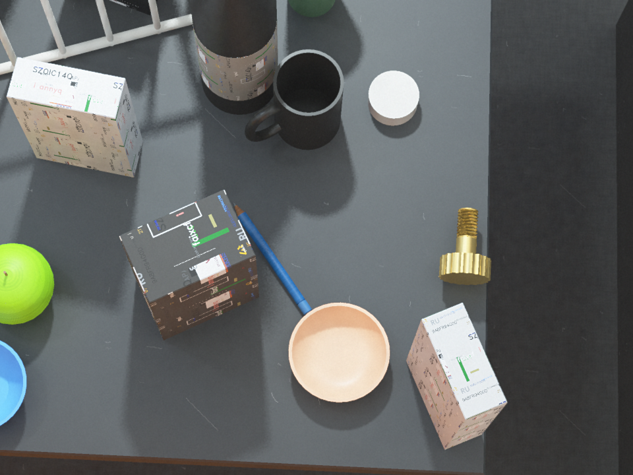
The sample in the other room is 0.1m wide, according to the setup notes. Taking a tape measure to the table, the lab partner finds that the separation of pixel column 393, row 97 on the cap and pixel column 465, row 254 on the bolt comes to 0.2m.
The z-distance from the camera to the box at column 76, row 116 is 1.6m.
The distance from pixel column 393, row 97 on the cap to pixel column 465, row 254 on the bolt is 0.2m.
